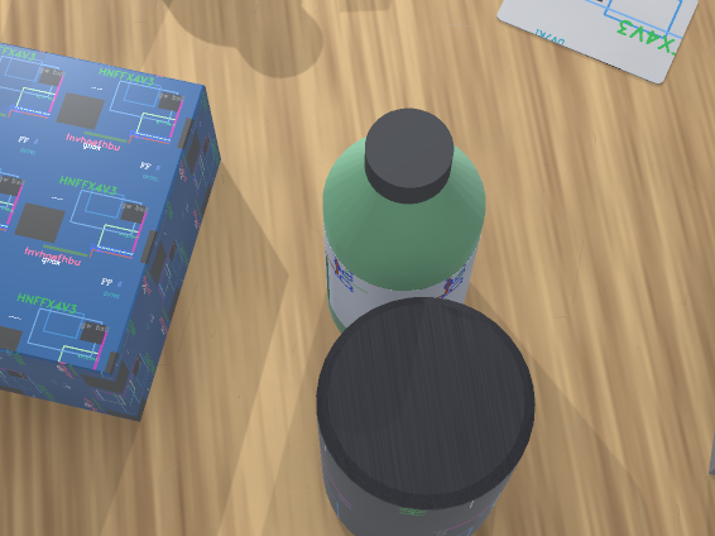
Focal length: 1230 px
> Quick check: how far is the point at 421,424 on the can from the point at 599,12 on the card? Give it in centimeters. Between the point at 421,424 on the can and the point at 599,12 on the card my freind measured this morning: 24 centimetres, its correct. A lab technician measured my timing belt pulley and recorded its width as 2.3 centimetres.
24 centimetres
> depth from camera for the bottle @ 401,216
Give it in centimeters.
around 37.1 centimetres
